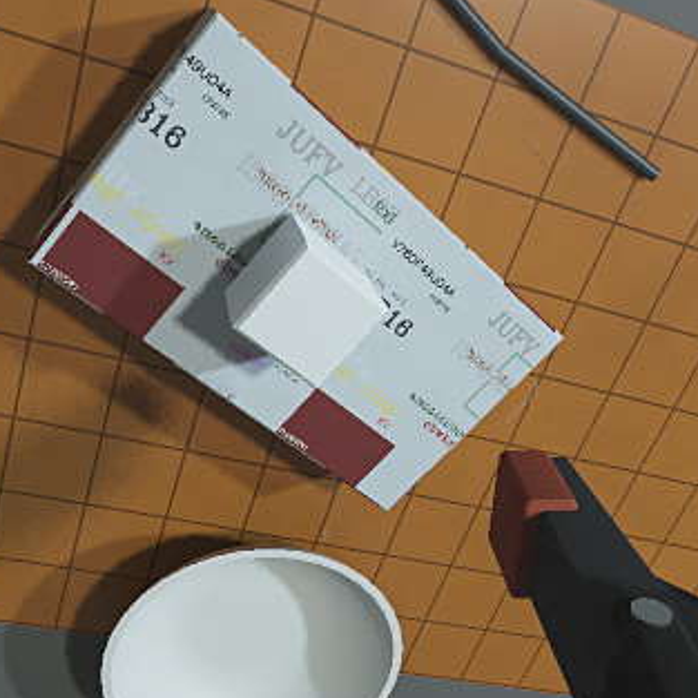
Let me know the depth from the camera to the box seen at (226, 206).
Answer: Maybe 8.1 inches.
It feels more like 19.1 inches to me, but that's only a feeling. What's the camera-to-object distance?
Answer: Approximately 8.1 inches.
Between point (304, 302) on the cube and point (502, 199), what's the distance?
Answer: About 3.4 inches, straight-line.
